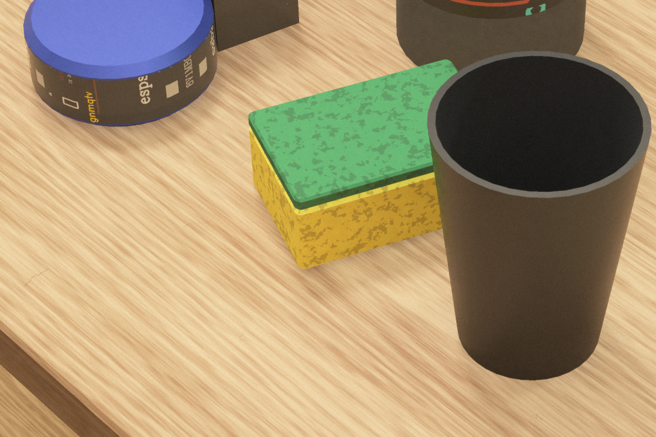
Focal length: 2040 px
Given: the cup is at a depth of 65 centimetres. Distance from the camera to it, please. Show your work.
Distance ~ 65.0 cm (given)
There's nothing to calculate: the depth is 65.0 cm.
